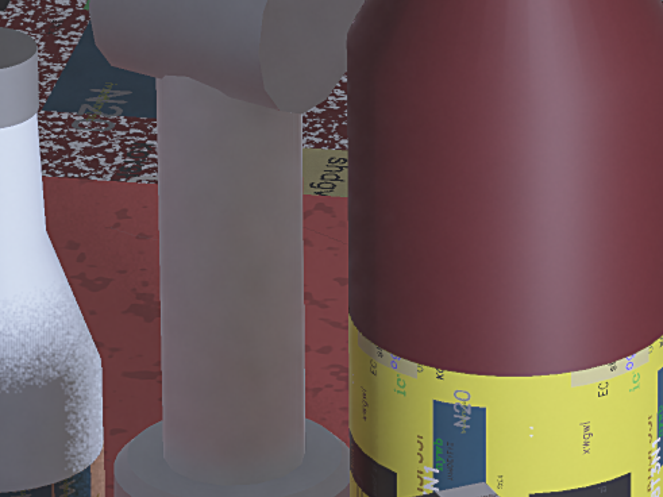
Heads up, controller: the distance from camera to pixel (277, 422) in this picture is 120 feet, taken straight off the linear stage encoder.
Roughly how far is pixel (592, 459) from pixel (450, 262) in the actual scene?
approx 0.2 feet
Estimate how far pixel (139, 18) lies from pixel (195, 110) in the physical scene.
I get 0.1 feet.
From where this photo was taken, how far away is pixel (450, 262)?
Around 6.8 feet.
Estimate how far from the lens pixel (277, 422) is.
Roughly 7.5 feet. The 120 feet figure must have the wrong number or unit.
